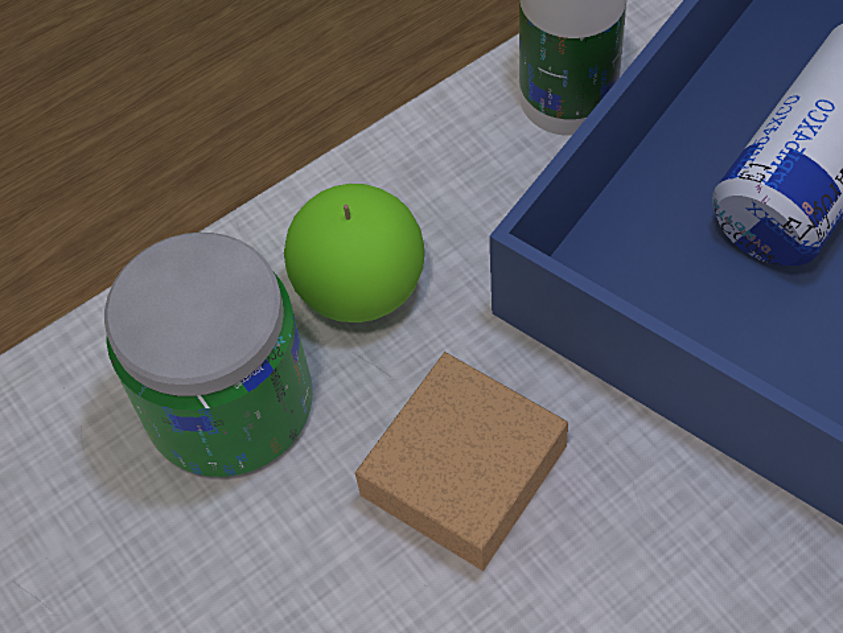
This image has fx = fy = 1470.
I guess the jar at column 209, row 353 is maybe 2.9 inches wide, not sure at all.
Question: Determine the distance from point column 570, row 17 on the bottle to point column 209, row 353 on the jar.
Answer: Roughly 9.8 inches.

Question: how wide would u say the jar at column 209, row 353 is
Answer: Roughly 3.2 inches.

